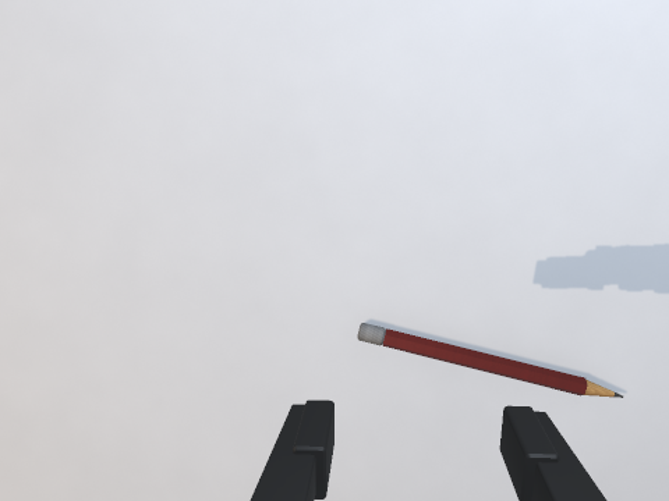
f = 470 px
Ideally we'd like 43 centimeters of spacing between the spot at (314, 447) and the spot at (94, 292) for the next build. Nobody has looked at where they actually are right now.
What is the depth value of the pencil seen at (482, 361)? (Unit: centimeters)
20.6
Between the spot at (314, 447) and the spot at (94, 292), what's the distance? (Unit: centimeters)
18.7
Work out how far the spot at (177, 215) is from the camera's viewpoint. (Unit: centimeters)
23.1
